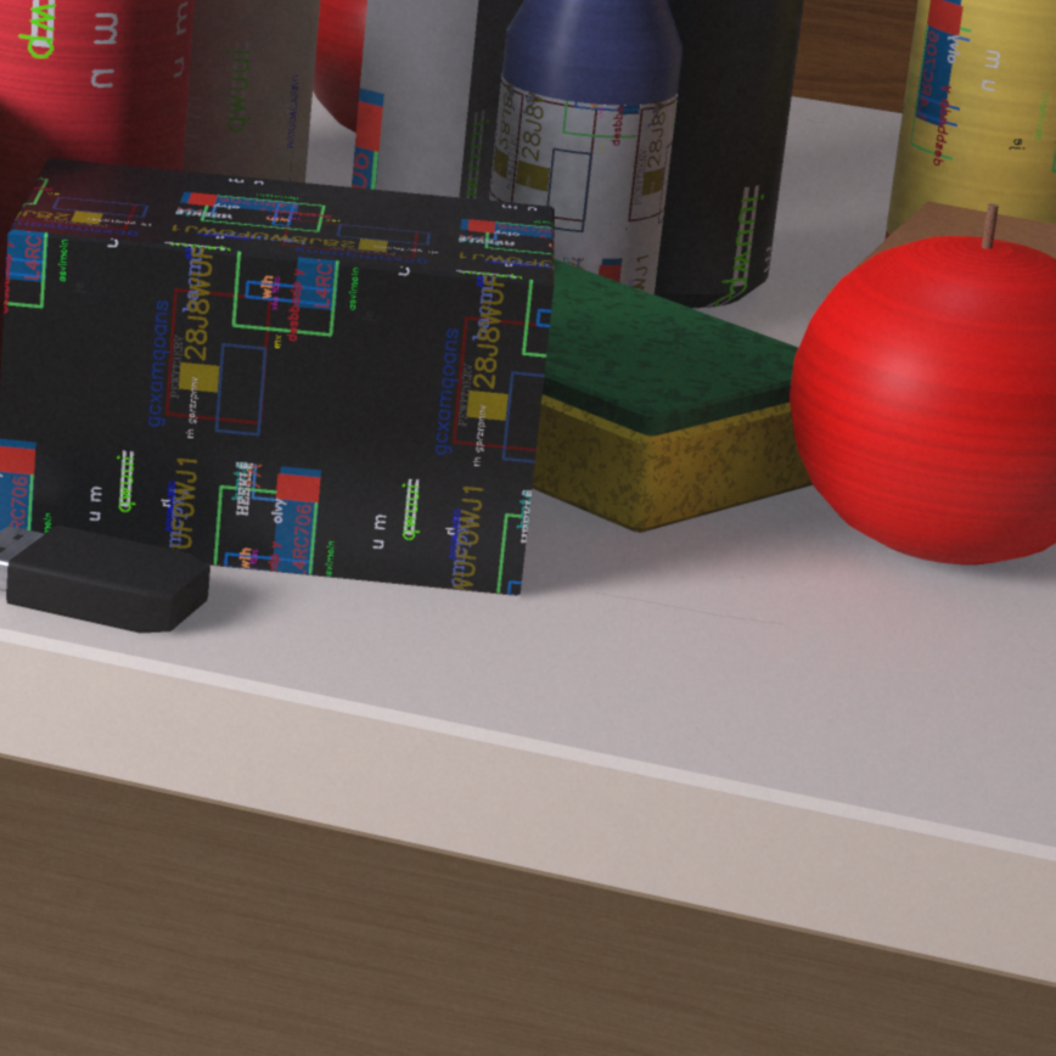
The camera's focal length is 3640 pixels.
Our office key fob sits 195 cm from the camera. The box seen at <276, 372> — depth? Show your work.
True span ≈ 12.0 cm
Edge pixels: (3, 348), (540, 401)
Span in the image = √((540 − 3)² + (401 − 348)²) = 540 px
Distance = focal length × true span ÷ span in the image = 3640 × 12.0 ÷ 540 = 80.9 cm
